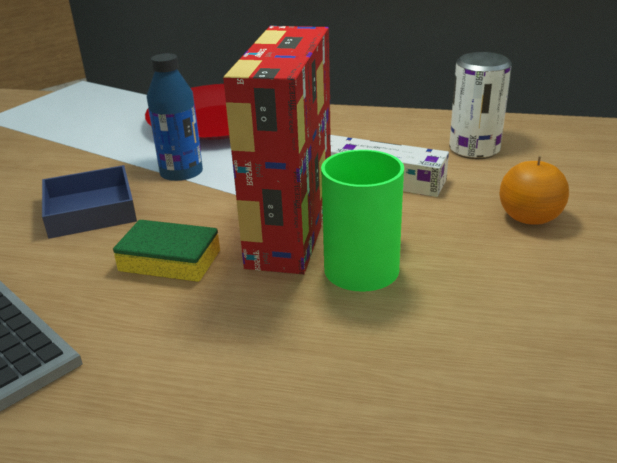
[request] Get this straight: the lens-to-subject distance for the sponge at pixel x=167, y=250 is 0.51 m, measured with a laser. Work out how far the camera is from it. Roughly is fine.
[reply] 0.51 m.
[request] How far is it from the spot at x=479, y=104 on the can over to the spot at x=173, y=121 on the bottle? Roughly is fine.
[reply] Approximately 0.3 m.
